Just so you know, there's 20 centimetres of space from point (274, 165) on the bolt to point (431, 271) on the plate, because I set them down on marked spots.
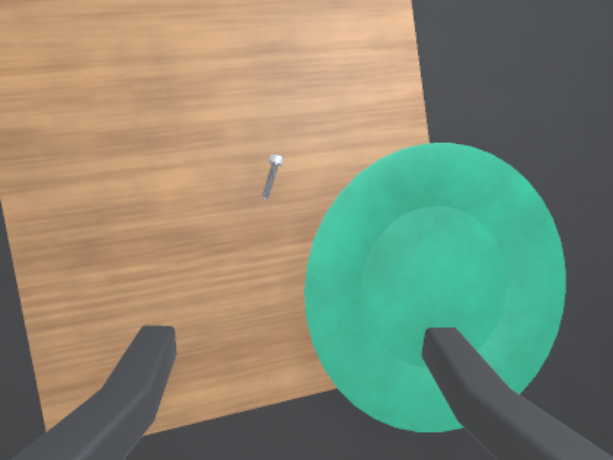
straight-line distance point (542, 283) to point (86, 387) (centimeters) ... 47.8
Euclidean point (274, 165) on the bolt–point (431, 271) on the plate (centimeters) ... 20
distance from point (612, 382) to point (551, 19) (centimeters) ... 42.9
